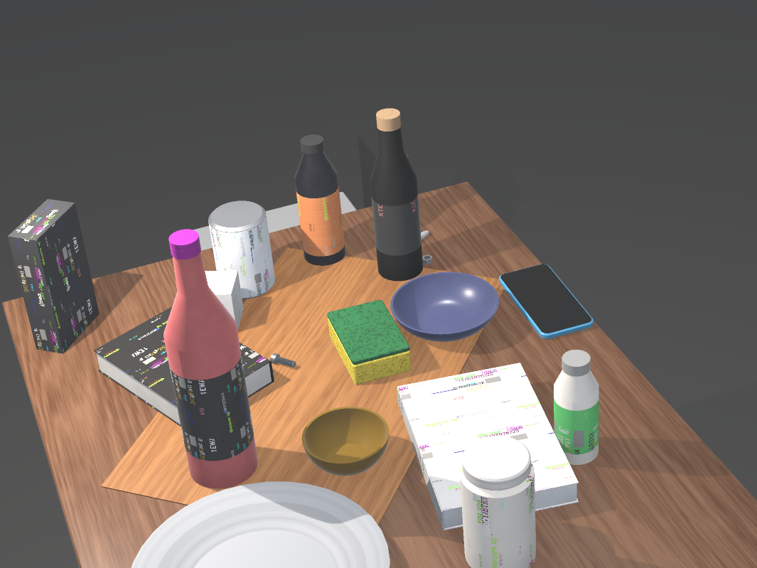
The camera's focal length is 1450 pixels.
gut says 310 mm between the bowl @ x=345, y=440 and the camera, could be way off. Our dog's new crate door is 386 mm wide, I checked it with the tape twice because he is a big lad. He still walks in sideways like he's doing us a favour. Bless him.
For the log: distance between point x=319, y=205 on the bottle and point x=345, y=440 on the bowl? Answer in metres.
0.38 m

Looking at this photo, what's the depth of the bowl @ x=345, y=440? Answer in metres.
1.63 m

